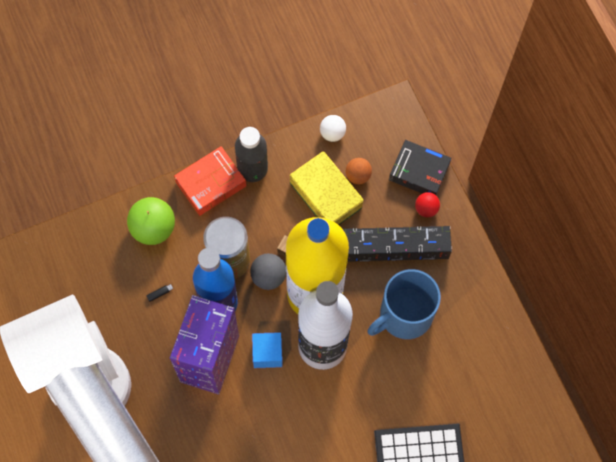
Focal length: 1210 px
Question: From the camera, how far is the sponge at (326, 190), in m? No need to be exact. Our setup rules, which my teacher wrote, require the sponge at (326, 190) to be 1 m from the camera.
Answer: 1.9 m

